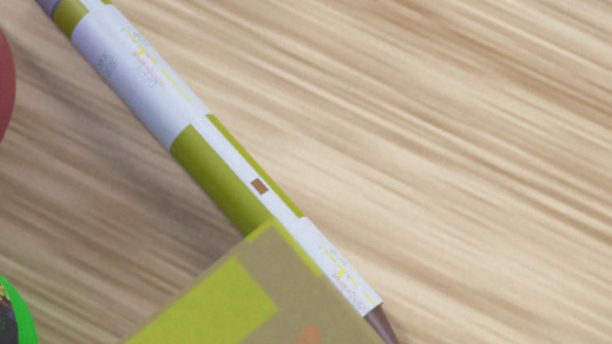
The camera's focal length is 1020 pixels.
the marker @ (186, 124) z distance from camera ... 22cm
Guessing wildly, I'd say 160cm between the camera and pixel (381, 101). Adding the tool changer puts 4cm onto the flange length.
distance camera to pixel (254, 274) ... 9cm
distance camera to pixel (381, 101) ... 23cm
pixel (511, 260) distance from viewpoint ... 22cm
